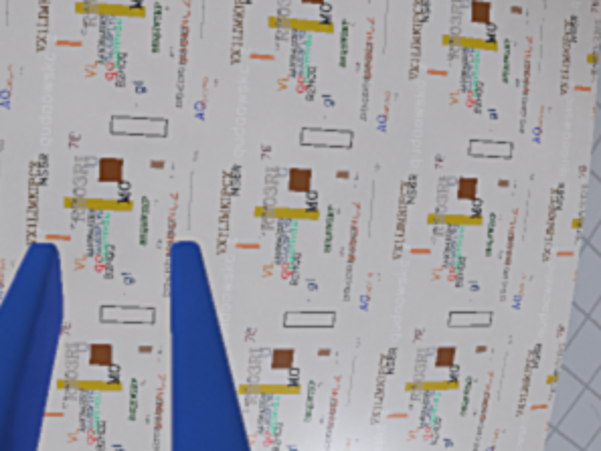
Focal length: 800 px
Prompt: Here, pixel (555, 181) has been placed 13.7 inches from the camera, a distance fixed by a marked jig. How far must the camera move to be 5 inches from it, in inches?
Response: That comes to 8.7 inches.

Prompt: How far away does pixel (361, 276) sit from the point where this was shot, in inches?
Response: That's 13 inches.

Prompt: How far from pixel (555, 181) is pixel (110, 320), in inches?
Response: Straight line: 7.9 inches.

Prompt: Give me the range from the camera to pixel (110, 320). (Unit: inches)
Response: That's 12.1 inches.

